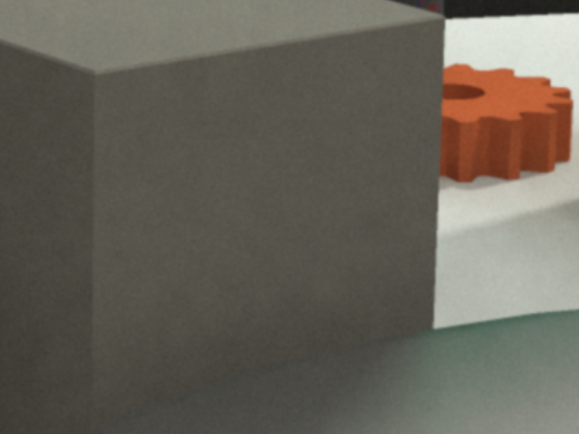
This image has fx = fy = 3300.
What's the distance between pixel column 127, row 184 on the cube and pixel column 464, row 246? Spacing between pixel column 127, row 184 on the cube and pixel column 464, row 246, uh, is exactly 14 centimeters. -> 14 centimeters.
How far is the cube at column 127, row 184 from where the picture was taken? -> 42.2 centimeters.
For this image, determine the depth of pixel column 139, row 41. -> 43.1 centimeters.
